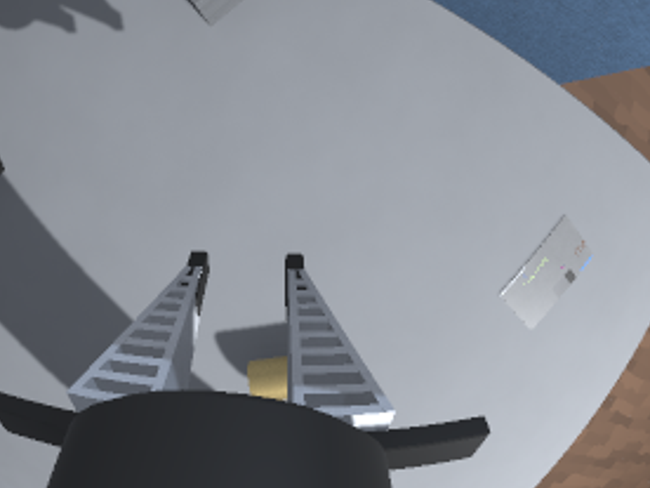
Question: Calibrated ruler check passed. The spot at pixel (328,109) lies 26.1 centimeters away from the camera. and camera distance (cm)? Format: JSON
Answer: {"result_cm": 26.1}

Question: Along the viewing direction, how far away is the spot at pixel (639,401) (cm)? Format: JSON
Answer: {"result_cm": 130.5}

